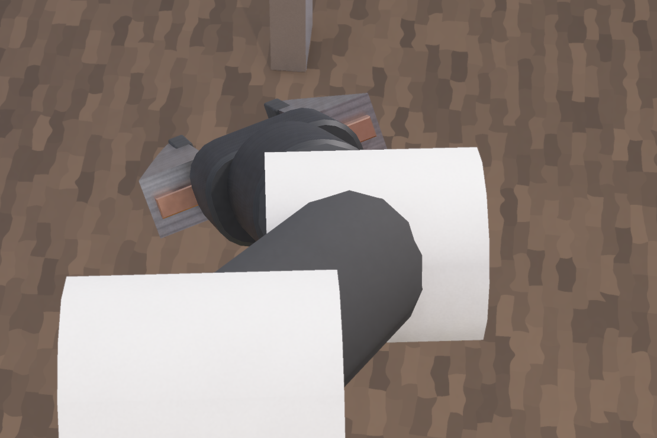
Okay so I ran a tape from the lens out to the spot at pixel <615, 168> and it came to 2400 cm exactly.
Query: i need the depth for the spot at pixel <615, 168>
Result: About 2386 millimeters, going by the photo. Is 2400 cm a typo?
